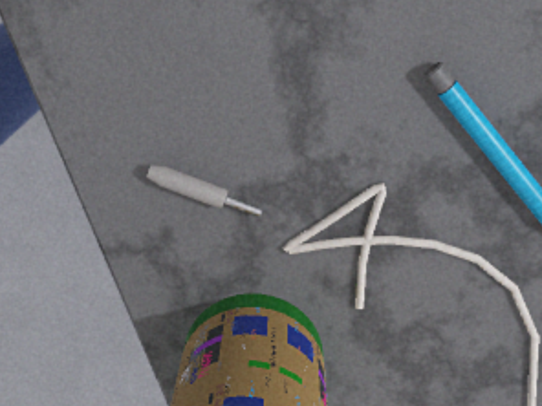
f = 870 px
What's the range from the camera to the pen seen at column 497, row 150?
0.38 metres
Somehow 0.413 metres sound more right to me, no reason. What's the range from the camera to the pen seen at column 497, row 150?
0.38 metres
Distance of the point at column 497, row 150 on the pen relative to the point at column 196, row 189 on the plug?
0.133 metres
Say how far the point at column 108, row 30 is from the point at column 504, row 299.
0.221 metres
